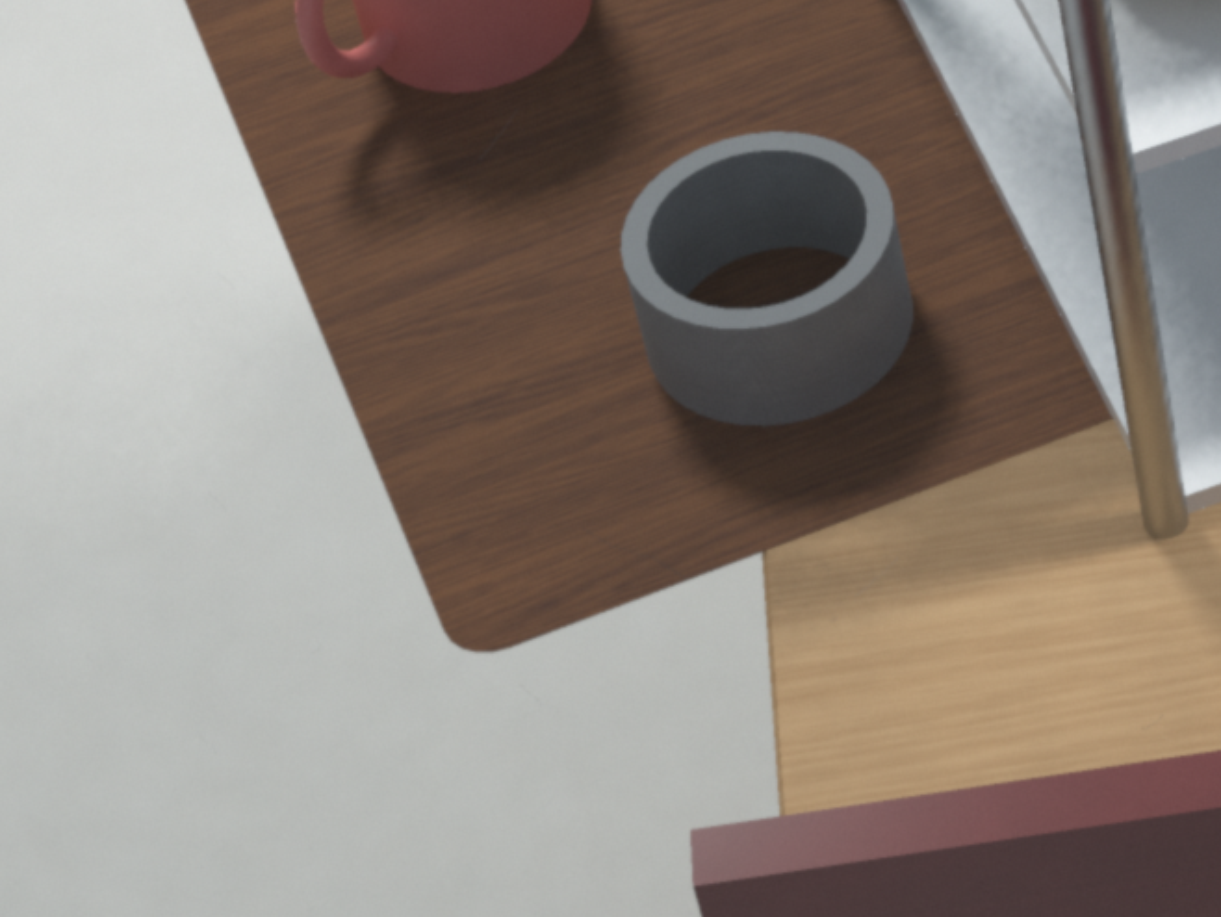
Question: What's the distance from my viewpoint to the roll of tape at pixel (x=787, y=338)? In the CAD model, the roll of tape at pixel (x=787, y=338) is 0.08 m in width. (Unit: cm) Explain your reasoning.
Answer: True span ≈ 8.0 cm (from the question)
Edge pixels: (637, 311), (900, 245)
Span in the image = sqrt((900 - 637)^2 + (311 - 245)^2) = 271 px
Focal length ≈ 4880 px
Distance from the camera = focal length * true span / span in the image = 4880 * 8.0 / 271 = 144.1 cm
